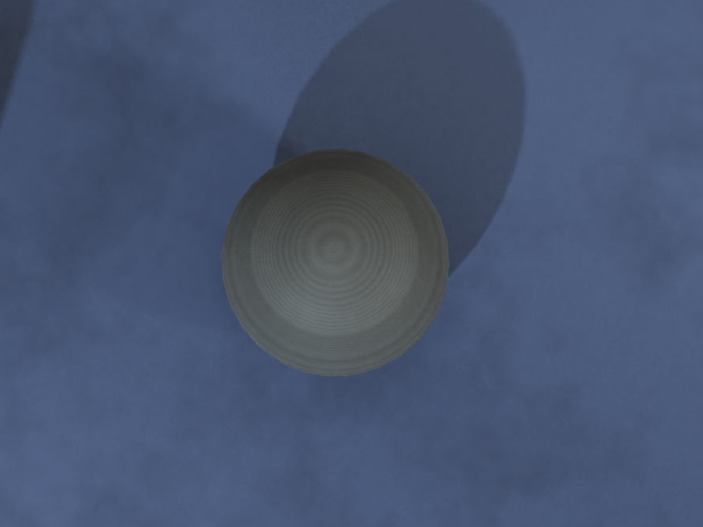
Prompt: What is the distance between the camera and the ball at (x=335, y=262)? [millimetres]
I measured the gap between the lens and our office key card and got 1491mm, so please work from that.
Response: The depth is 565mm.

